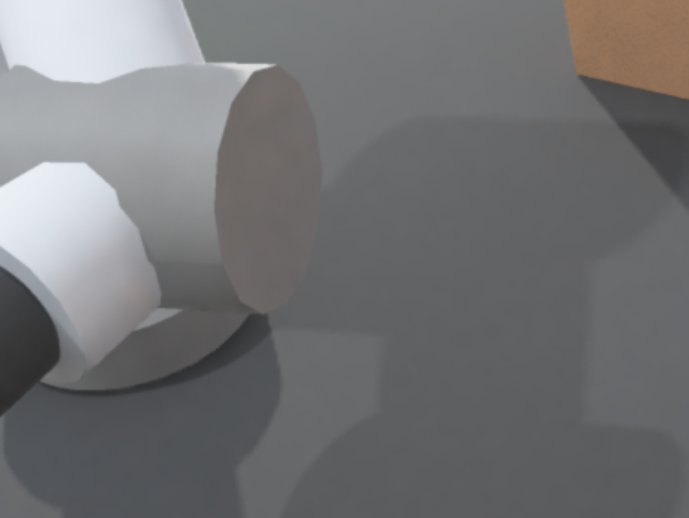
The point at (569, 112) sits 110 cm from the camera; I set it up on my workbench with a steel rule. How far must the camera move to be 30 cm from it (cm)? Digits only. 80
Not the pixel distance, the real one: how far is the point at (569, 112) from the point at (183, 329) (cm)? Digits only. 21
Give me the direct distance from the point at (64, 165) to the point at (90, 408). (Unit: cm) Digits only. 21
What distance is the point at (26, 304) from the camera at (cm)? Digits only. 79
